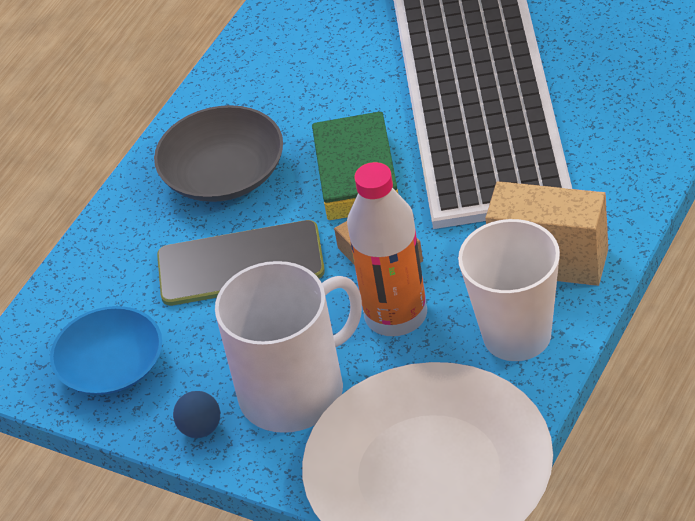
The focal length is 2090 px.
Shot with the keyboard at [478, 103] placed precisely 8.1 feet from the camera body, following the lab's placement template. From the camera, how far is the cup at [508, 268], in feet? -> 7.3 feet
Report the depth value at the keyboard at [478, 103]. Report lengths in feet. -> 8.1 feet
